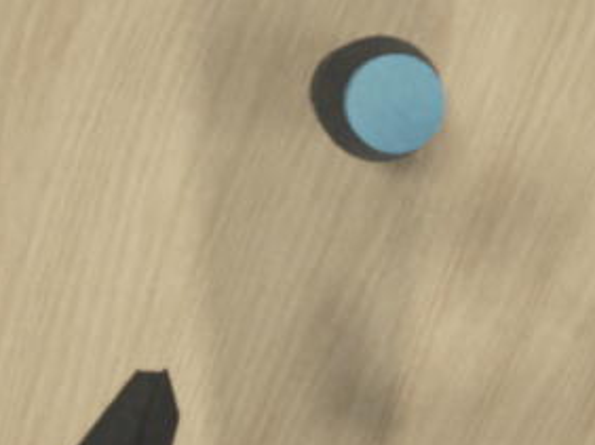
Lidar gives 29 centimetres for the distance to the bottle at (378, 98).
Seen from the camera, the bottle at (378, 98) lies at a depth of 29 centimetres.
